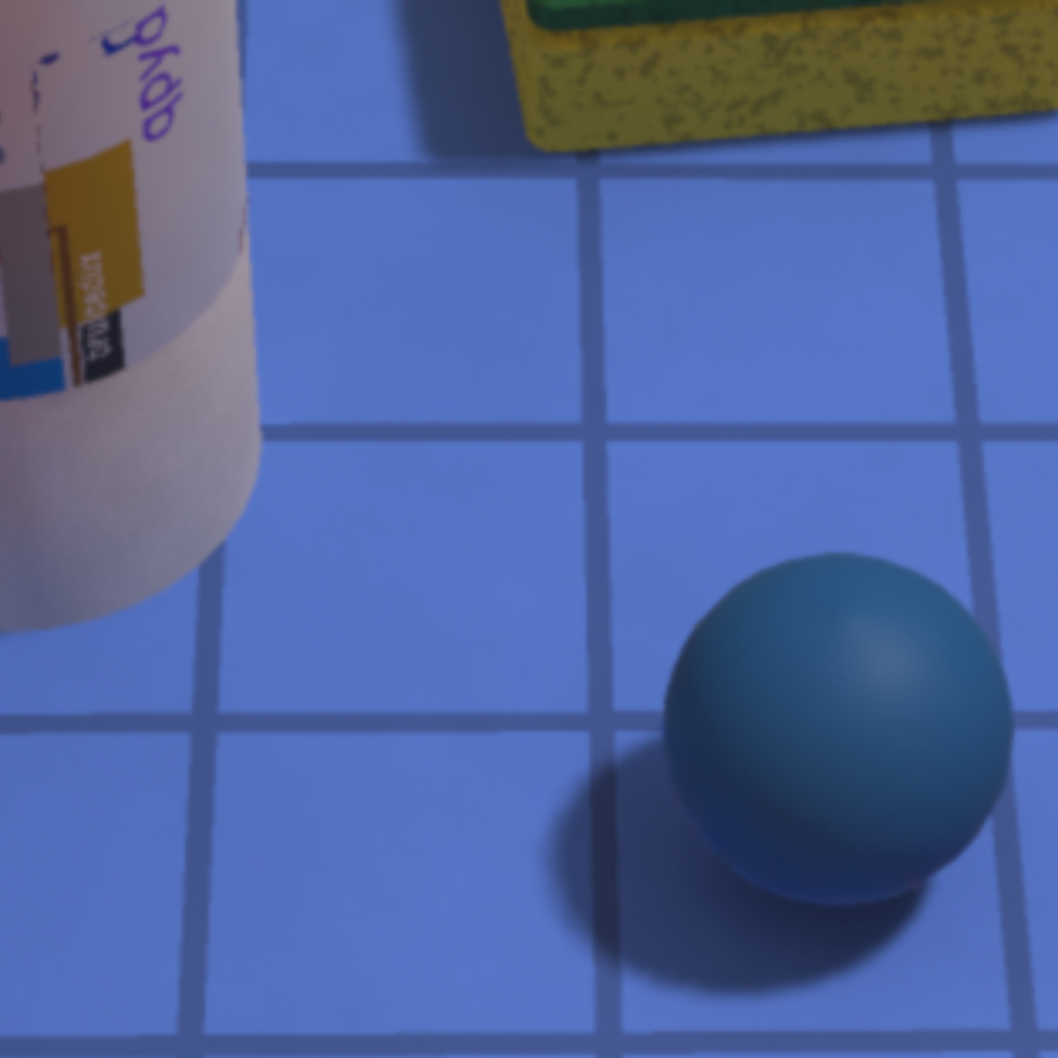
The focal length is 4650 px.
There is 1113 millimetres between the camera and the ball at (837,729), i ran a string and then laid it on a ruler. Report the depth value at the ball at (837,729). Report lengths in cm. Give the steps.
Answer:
Distance ~ 111.3 cm (your figure)
No estimate is needed, so the answer is 111.3 cm.
